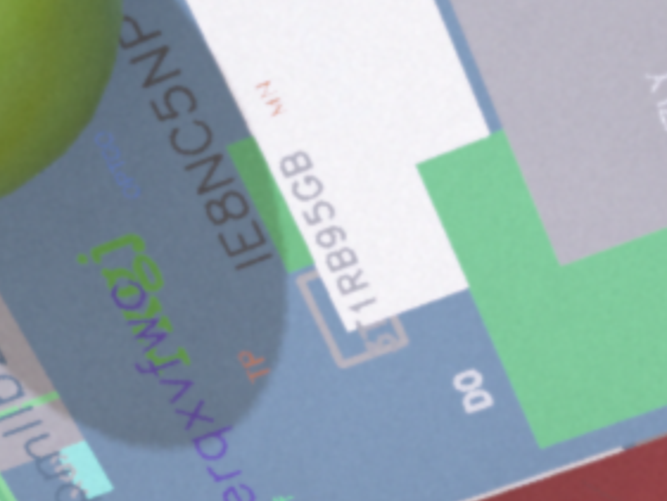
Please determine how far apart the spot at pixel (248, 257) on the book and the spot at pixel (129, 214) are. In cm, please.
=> That's roughly 1.4 centimeters.
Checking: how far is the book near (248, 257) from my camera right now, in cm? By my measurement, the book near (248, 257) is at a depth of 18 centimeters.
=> The answer is 18 centimeters.
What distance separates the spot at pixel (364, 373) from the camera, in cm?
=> It's 18.2 centimeters away.
